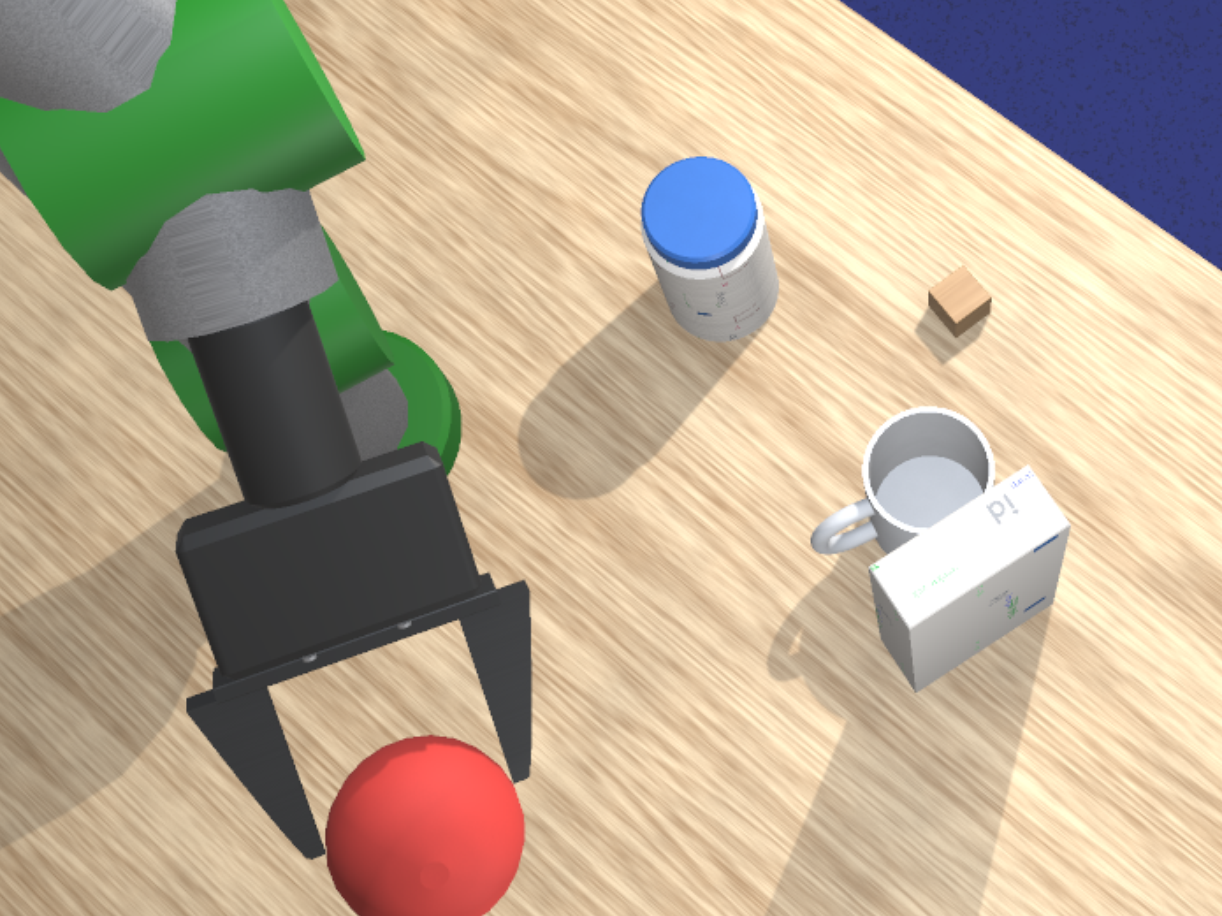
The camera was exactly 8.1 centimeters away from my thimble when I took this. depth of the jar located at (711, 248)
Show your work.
Physical size ~ 6.4 cm
Edges: (654, 267), (766, 230)
Apparent size = sqrt((766 - 654)**2 + (267 - 230)**2) = 118 px
Focal length ~ 1980 px
Distance = focal length * physical size / apparent size = 1980 * 6.4 / 118 = 107.4 cm
